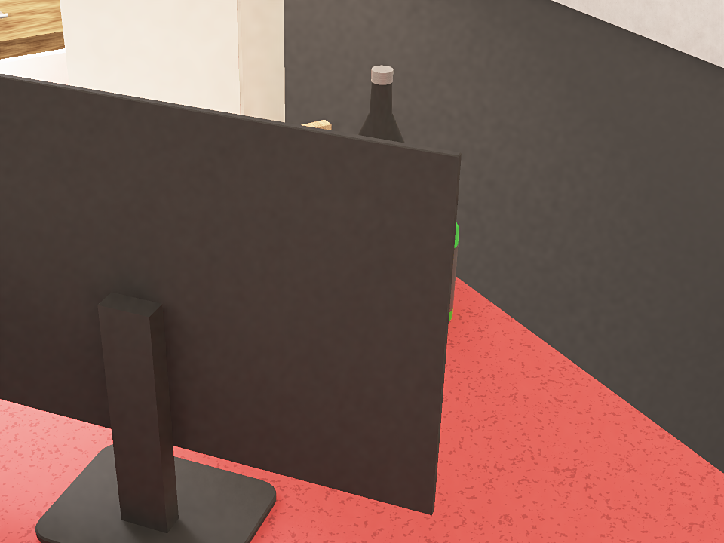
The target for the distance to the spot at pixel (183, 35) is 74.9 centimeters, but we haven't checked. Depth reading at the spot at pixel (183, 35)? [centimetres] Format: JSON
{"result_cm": 121.2}
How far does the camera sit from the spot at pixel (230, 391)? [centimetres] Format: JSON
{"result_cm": 109.6}
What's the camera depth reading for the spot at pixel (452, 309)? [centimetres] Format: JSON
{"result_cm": 156.9}
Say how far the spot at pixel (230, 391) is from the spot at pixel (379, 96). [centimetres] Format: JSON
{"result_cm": 61}
